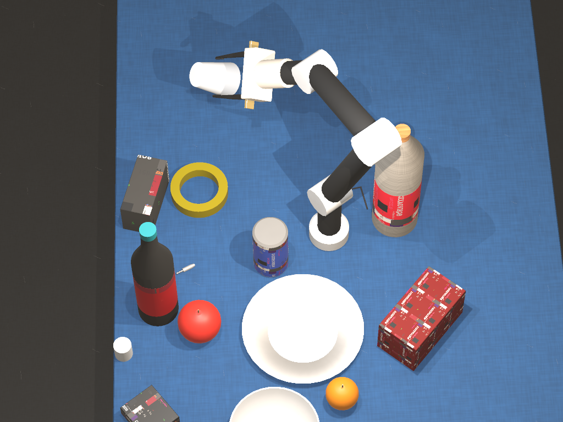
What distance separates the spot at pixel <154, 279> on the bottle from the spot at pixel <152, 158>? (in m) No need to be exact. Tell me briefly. About 0.3 m, straight-line.
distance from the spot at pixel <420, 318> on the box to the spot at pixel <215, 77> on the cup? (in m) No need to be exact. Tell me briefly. Approximately 0.6 m.
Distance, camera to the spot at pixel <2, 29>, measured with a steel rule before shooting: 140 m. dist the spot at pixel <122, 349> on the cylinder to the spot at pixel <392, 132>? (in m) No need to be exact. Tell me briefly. Looks like 0.7 m.
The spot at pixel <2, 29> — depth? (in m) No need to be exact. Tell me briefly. 140 m can't be right. It looks like about 4.7 m.
